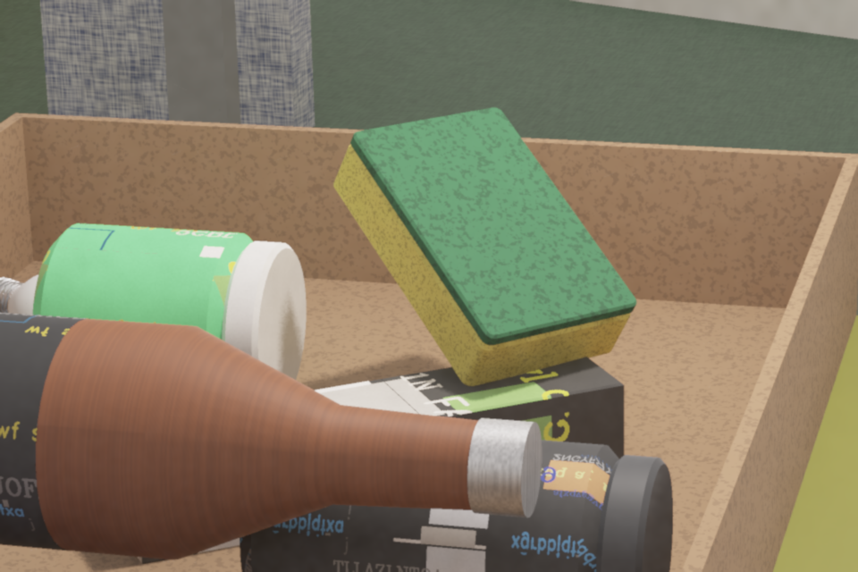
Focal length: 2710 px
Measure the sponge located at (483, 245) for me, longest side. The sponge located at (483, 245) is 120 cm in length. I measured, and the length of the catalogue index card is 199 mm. That 120 cm doesn't fit this picture. I'd estimate 116 mm.
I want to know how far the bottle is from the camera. 845 mm
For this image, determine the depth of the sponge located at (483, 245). 1046 mm
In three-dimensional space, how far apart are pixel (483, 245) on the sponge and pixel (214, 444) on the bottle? 229 mm
